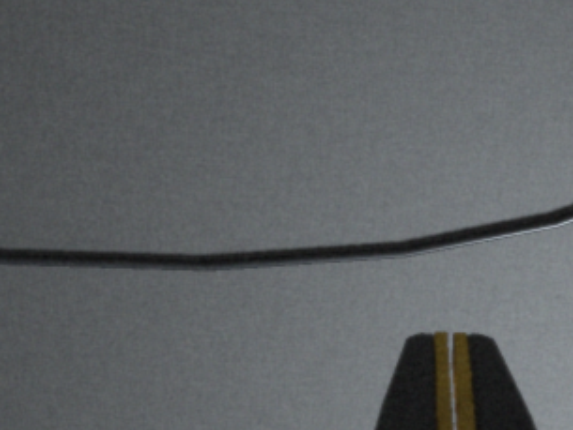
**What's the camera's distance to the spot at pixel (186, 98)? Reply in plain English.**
About 0.284 m.

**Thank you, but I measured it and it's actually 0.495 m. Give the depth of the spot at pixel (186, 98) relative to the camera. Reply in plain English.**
0.495 m.

